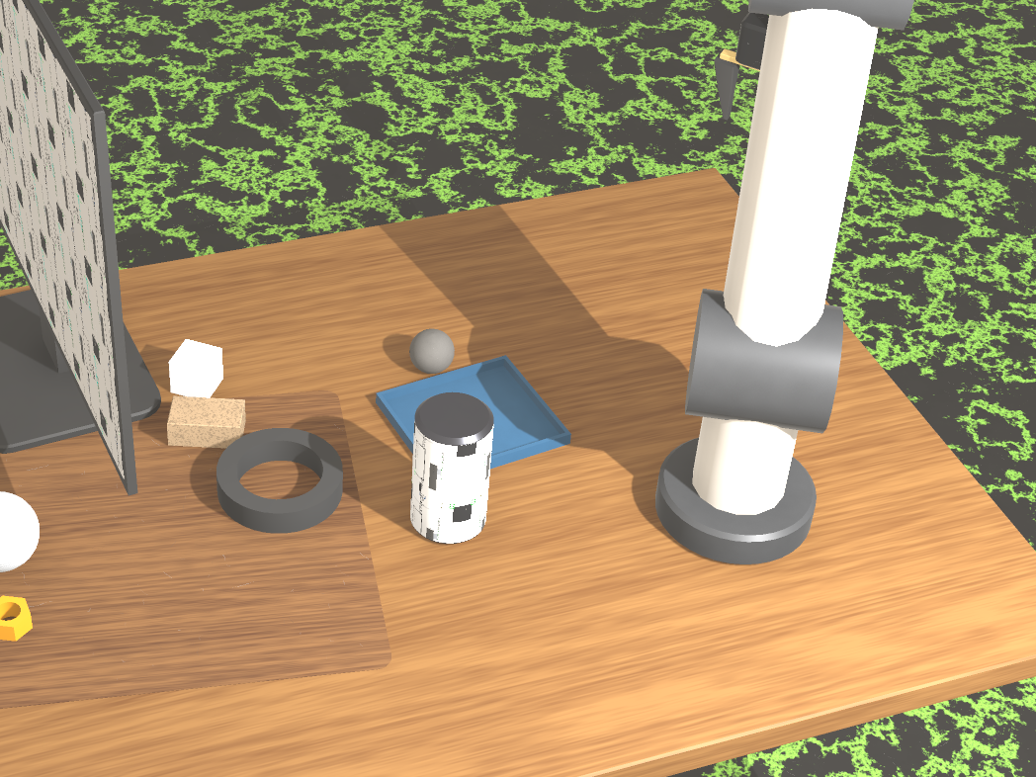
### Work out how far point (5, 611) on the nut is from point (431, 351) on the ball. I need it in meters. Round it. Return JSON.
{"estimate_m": 0.5}

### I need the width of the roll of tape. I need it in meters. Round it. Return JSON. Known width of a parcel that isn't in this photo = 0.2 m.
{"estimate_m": 0.1}

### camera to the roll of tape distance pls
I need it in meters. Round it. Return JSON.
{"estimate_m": 1.6}

